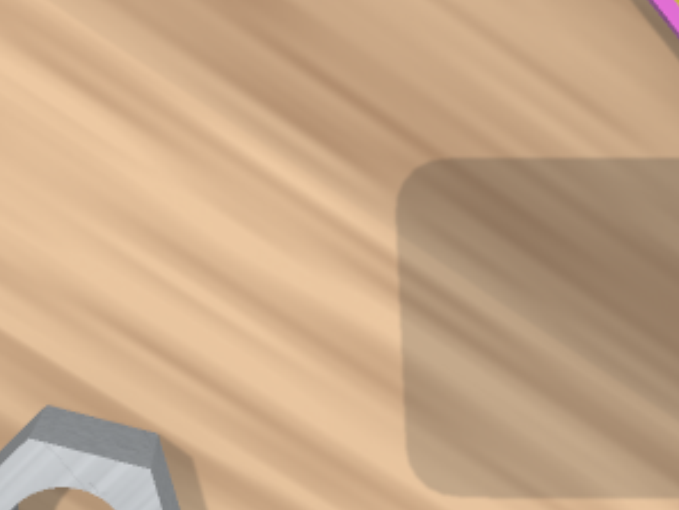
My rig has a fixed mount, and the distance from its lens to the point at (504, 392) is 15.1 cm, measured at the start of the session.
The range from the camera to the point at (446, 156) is 14.5 cm.
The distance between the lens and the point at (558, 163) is 14.7 cm.
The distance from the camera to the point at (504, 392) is 15.1 cm.
